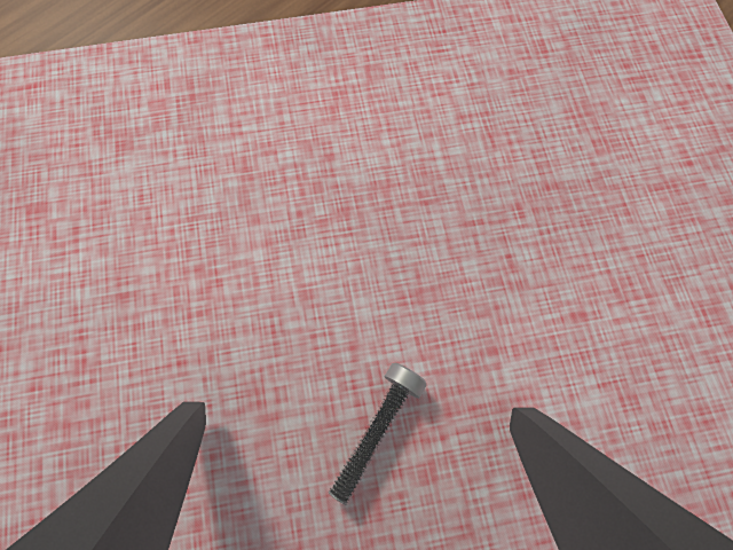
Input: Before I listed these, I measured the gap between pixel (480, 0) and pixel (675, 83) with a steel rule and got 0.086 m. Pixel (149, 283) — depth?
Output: Roughly 0.15 m
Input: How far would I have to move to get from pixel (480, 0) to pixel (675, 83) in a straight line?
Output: 0.086 m
